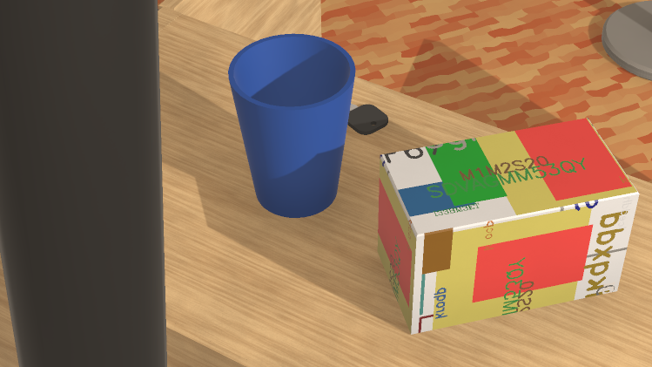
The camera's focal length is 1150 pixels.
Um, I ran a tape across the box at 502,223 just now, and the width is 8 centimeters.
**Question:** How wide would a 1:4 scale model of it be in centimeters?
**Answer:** 2 centimeters

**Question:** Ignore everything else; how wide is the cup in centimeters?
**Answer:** 5.1 centimeters

